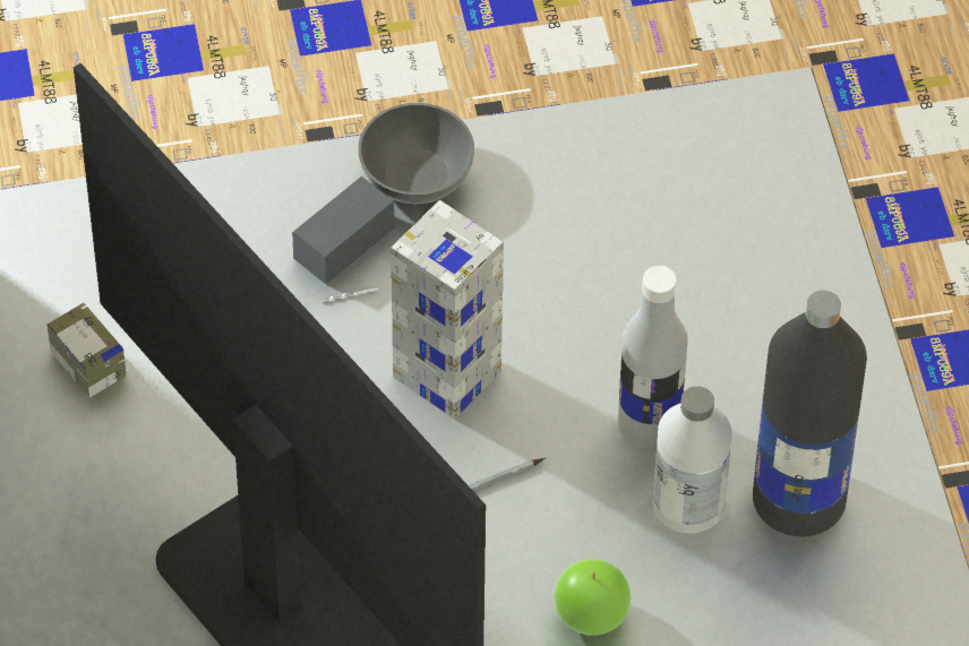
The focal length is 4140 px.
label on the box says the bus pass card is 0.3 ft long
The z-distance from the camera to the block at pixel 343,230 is 13.2 ft.
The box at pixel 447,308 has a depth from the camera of 12.4 ft.
